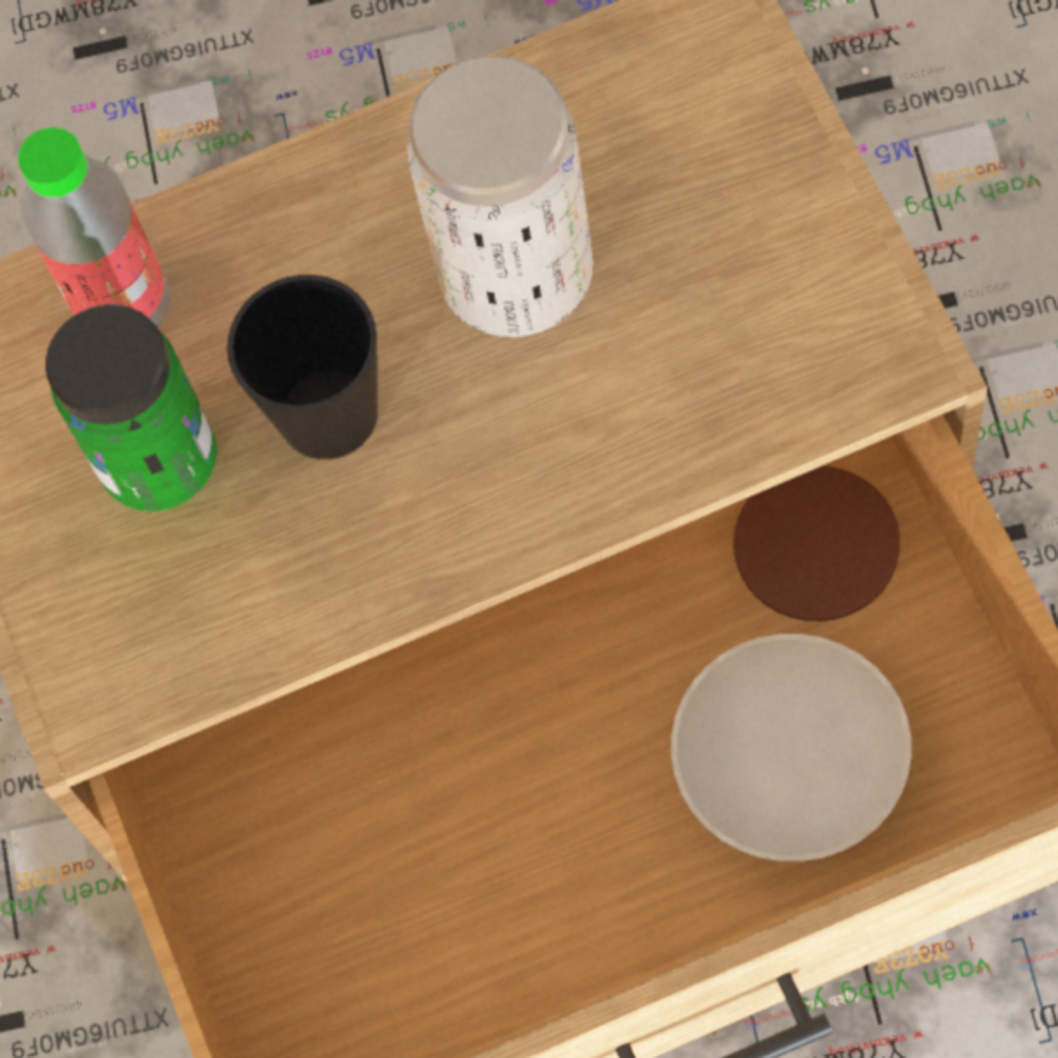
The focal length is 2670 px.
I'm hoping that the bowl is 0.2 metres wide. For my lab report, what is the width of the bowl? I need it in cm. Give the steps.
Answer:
Depth ≈ 136.9 cm
Endpoints: (685, 800), (895, 695)
Apparent size = √((895 − 685)² + (800 − 695)²) = 235 px
True size = depth × apparent size / focal length = 136.9 × 235 / 2670 = 12.0 cm
